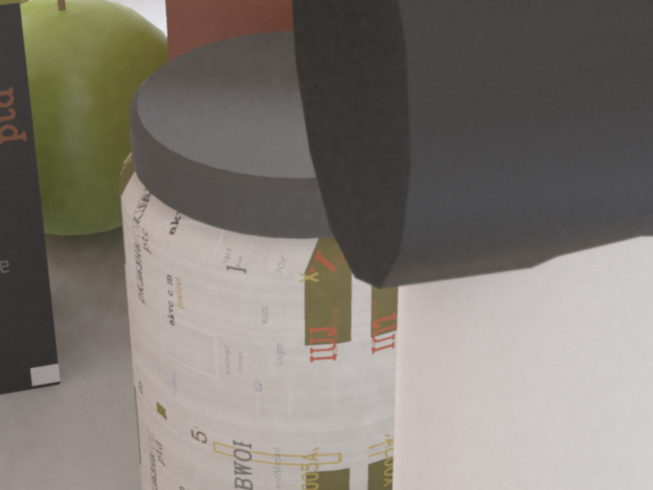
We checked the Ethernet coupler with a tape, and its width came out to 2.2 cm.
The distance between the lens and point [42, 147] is 50.8 cm.
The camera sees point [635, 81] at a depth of 19.4 cm.
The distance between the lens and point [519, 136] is 19.3 cm.
